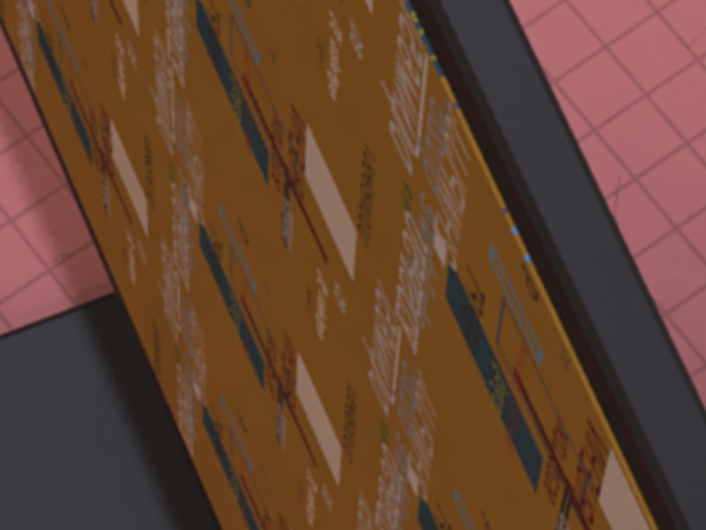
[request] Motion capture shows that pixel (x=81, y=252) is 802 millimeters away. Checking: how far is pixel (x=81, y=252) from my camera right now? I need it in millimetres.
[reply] 802 millimeters
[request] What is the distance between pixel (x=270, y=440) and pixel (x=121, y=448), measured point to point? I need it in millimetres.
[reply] 211 millimeters
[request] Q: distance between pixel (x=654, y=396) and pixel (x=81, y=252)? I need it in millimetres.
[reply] 440 millimeters
